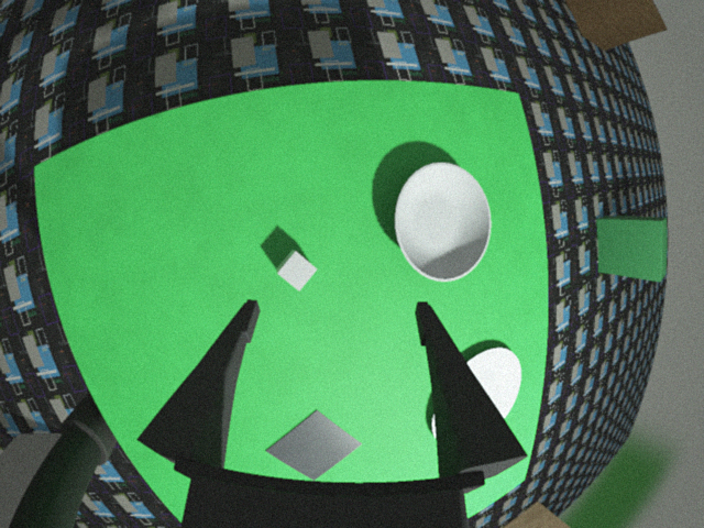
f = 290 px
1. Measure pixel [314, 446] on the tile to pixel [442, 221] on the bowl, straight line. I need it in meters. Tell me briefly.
Roughly 0.37 m in a straight line.
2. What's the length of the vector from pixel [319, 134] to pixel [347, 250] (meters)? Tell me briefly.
Around 0.145 m.
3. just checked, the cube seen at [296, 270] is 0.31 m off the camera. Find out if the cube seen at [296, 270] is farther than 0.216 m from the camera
Yes.
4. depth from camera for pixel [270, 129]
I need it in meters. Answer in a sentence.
The camera is 0.312 m from pixel [270, 129].
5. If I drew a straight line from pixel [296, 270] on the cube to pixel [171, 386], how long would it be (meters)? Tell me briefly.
0.229 m
